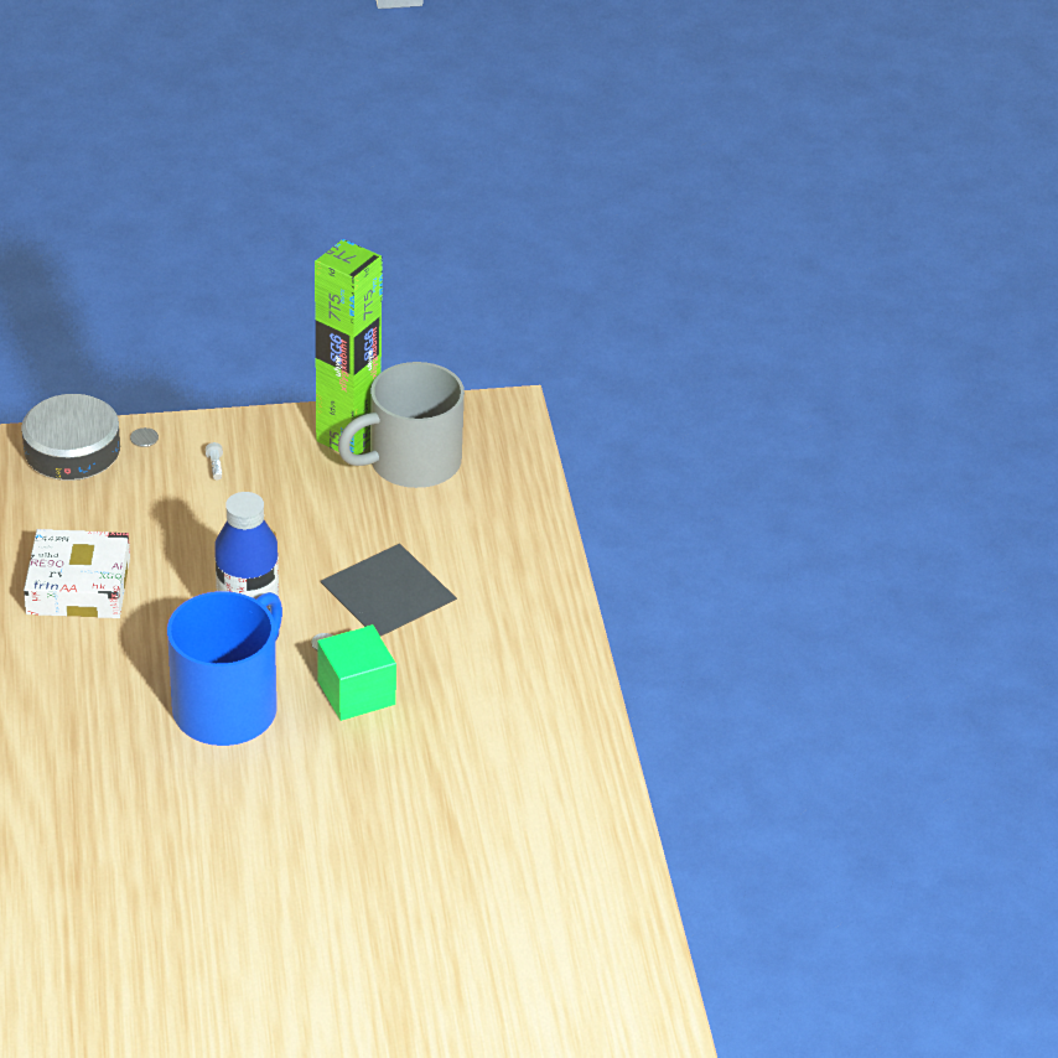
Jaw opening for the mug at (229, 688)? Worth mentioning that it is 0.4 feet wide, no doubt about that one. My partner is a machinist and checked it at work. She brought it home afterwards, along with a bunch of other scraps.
0.4 feet
